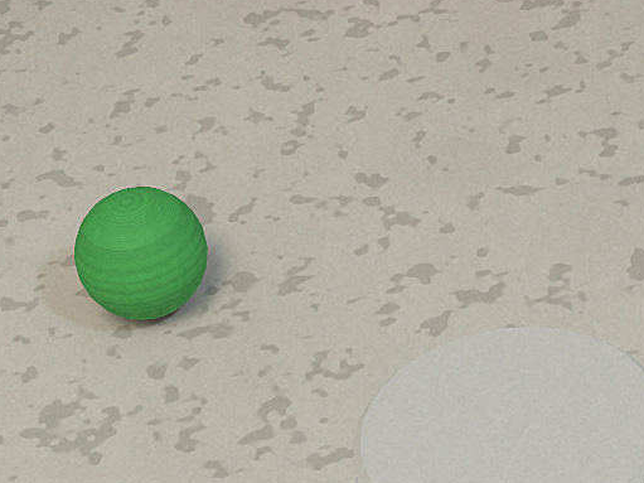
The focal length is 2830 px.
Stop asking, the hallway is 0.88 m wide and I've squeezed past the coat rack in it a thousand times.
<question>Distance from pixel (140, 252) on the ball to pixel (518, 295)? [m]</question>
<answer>0.12 m</answer>
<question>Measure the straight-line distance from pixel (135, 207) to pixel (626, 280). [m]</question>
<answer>0.16 m</answer>
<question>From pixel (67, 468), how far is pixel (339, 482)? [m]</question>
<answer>0.09 m</answer>
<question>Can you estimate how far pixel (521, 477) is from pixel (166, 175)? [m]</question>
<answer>0.33 m</answer>
